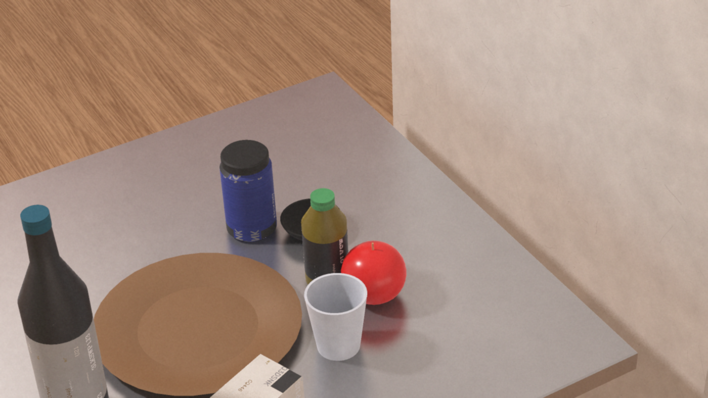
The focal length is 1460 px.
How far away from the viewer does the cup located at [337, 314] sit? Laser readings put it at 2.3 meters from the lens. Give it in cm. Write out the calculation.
Depth ≈ 230.0 cm (given)
There's nothing to calculate: the depth is 230.0 cm.
